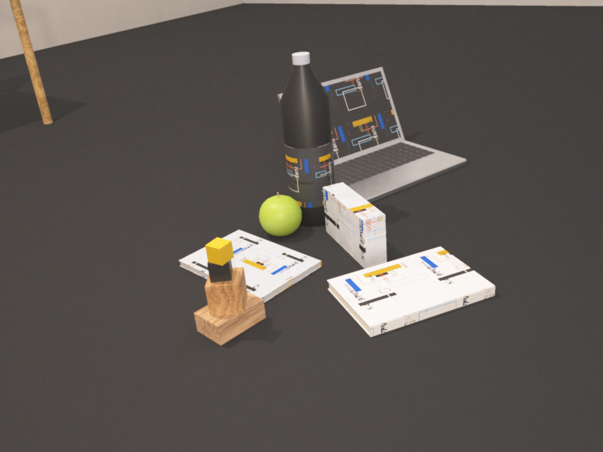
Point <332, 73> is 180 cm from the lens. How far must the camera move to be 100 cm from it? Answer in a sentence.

It works out to 80 cm.

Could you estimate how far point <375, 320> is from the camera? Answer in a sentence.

The range from the camera to point <375, 320> is 68.2 cm.

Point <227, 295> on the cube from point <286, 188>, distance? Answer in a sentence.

Measured point to point, point <227, 295> on the cube and point <286, 188> are 41.4 cm apart.

